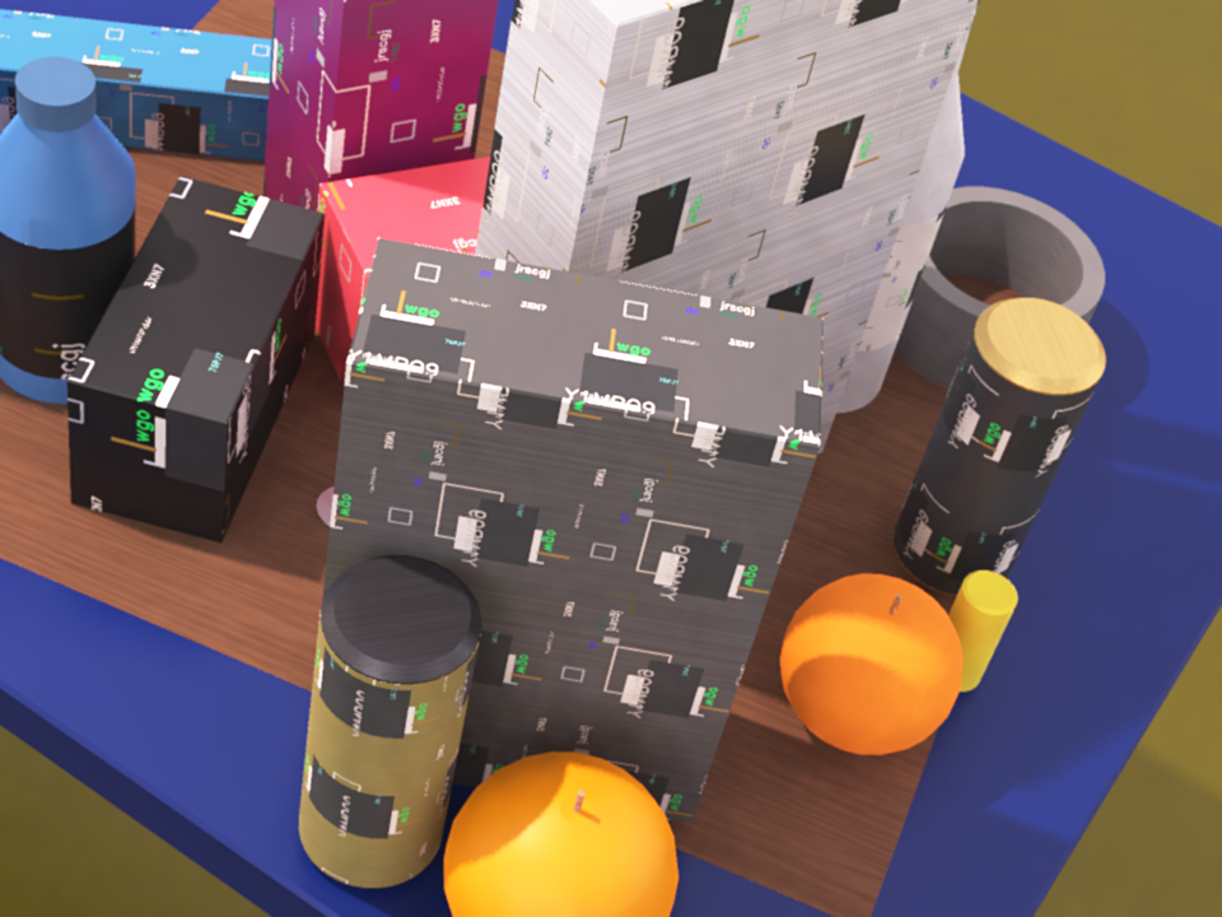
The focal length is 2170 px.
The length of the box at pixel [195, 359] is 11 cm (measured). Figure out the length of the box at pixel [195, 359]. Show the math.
Real size = 11.0 cm (as stated)
No estimate is needed, so the answer is 11.0 cm.
